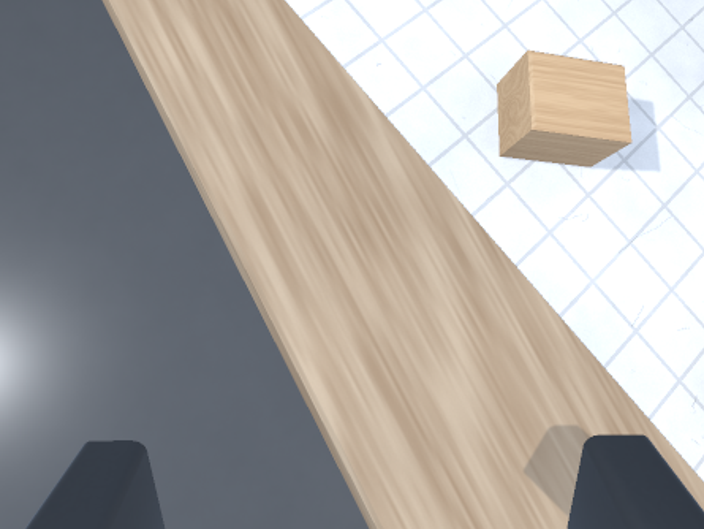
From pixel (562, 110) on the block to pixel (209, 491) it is 0.701 meters.
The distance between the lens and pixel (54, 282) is 0.76 meters.
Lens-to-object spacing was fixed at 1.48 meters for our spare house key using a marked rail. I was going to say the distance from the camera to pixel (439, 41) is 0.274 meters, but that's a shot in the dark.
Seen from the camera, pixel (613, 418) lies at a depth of 0.235 meters.
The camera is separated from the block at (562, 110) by 0.224 meters.
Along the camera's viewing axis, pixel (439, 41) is 0.254 meters out.
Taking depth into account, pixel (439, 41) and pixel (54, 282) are 0.691 meters apart.
